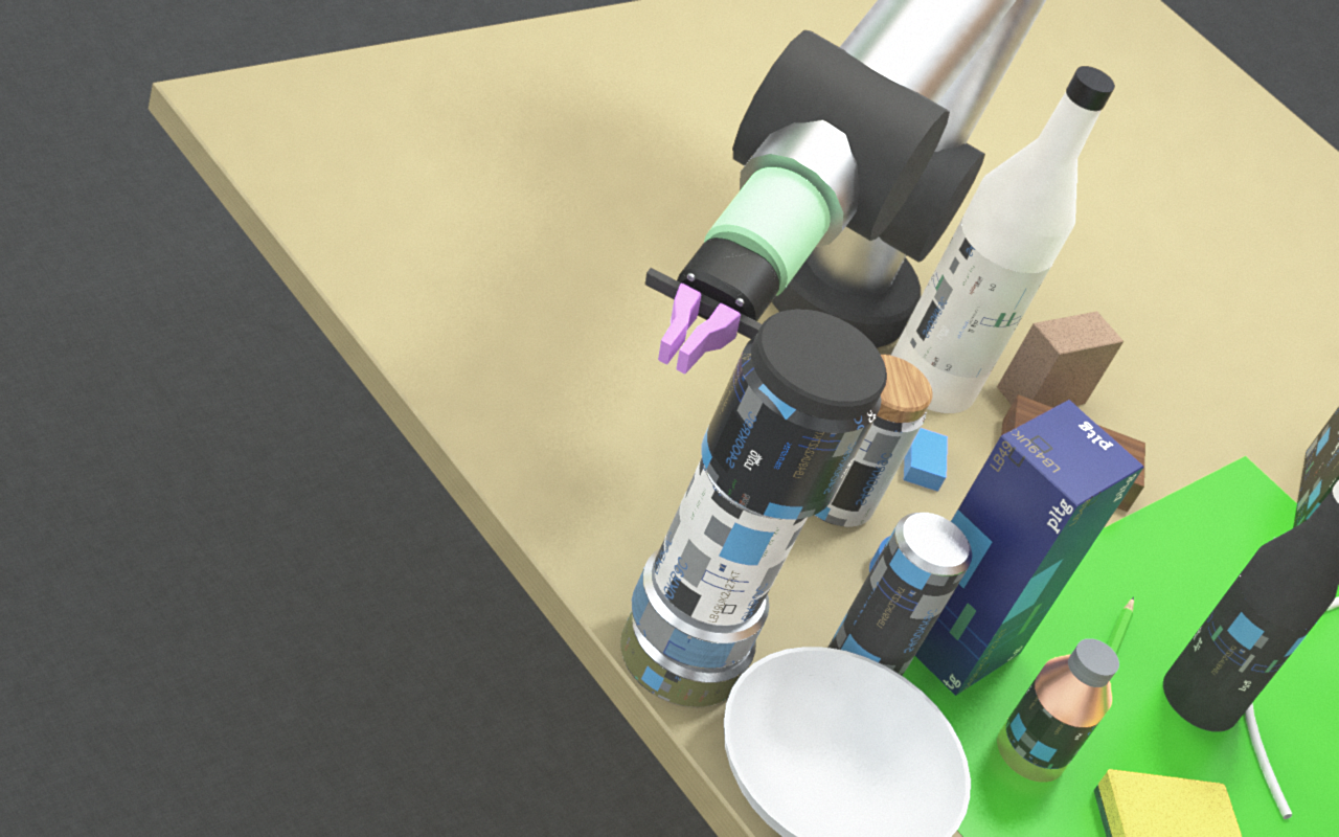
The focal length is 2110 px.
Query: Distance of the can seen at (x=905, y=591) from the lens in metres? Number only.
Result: 1.35
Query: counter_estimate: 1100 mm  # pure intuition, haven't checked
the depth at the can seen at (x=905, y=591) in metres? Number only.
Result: 1.35
